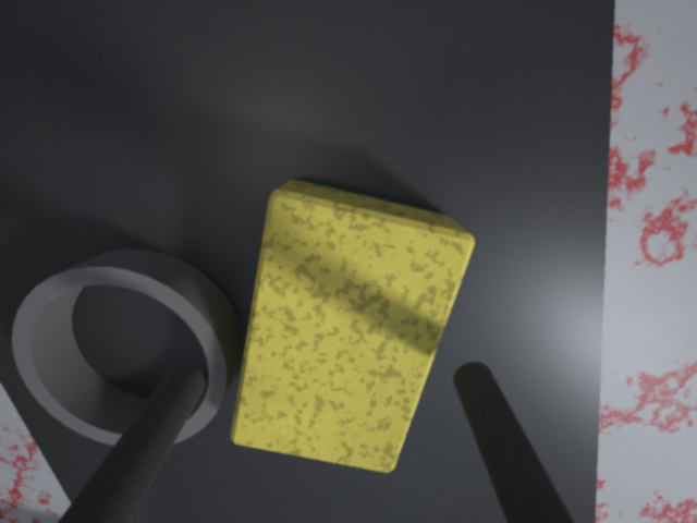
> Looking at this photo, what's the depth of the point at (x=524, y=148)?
Around 0.15 m.
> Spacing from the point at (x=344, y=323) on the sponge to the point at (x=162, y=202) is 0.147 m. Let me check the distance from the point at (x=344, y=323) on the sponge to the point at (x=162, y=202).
0.147 m.
